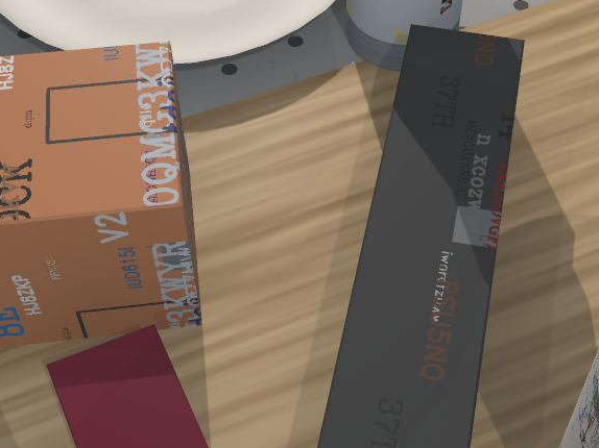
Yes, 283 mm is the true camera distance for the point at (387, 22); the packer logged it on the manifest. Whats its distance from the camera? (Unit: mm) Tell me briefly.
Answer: The distance between the lens and the point at (387, 22) is 283 mm.
